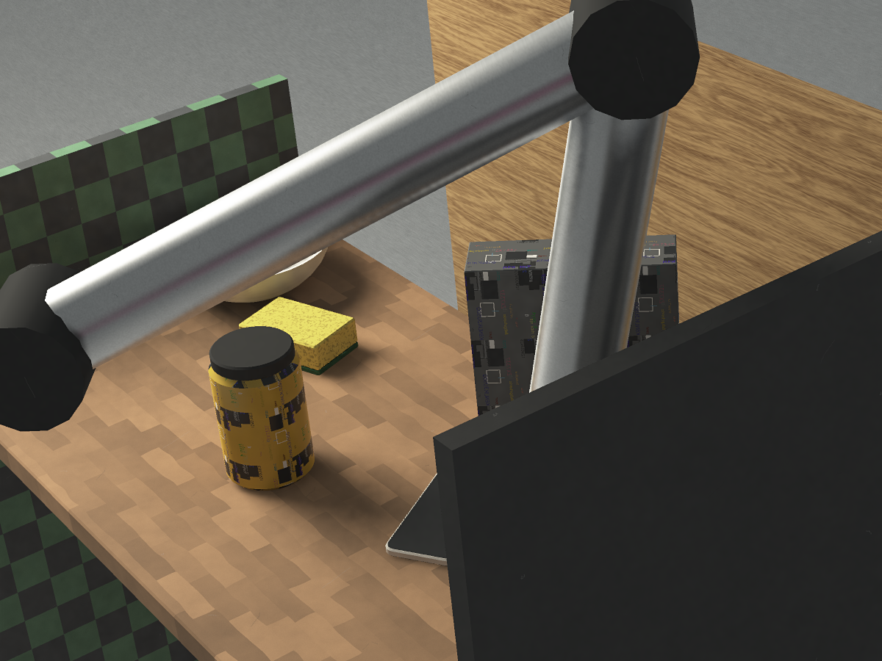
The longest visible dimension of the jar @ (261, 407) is 0.16 meters.
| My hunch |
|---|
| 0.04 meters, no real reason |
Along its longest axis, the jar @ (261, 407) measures 0.16 meters.
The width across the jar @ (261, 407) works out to 0.09 meters.
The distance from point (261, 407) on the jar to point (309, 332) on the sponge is 0.26 meters.
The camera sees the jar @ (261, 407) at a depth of 1.86 meters.
